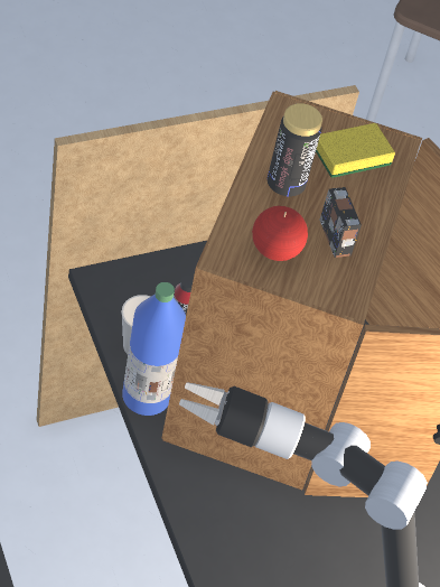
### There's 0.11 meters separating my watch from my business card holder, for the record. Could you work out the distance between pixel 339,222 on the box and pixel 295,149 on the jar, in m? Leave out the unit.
0.13

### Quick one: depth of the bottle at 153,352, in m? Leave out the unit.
2.26

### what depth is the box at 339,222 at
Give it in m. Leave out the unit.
2.01

